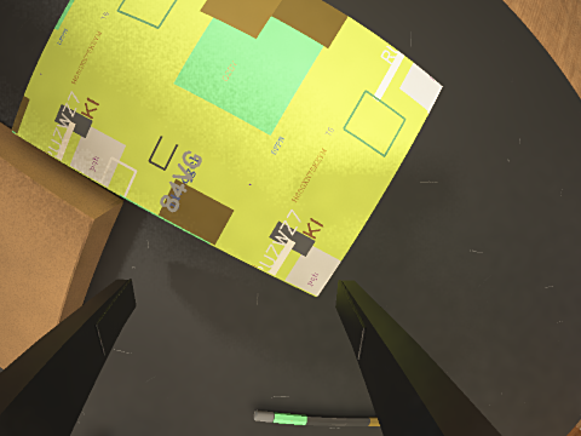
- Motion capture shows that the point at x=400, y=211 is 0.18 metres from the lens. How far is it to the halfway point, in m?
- 0.09 m
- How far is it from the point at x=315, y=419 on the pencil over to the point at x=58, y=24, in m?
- 0.297 m
